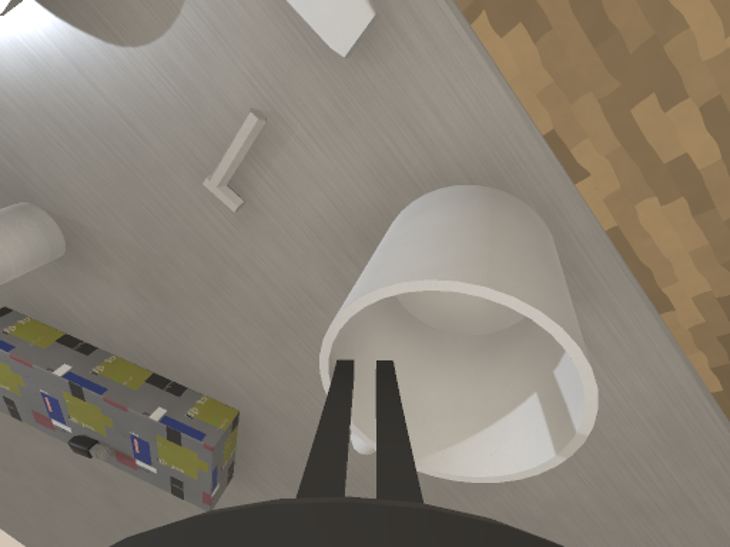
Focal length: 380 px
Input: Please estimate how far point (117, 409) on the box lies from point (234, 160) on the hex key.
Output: 21 cm
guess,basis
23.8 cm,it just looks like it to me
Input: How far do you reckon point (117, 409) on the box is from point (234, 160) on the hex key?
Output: 21 cm
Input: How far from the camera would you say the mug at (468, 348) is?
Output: 17.9 cm
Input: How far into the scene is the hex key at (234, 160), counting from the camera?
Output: 17.5 cm
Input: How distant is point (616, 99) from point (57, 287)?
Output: 80.5 cm
